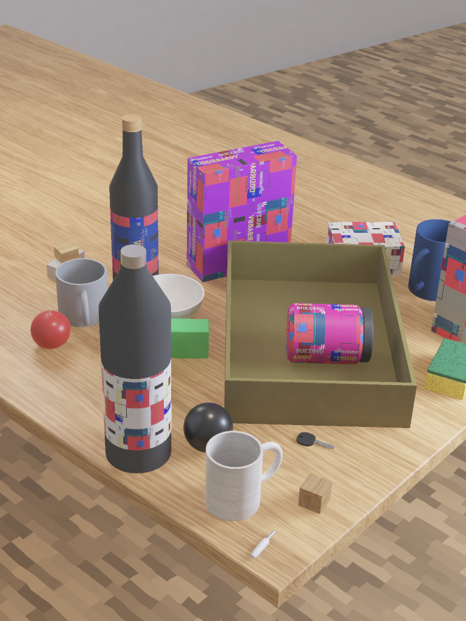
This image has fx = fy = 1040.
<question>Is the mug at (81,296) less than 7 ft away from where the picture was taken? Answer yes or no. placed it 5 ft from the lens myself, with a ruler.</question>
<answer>Yes.</answer>
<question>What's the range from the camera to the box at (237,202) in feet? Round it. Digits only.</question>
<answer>5</answer>
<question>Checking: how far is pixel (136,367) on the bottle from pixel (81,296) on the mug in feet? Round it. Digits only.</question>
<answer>1</answer>
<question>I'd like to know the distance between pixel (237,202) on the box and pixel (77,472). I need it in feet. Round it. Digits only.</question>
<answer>4</answer>
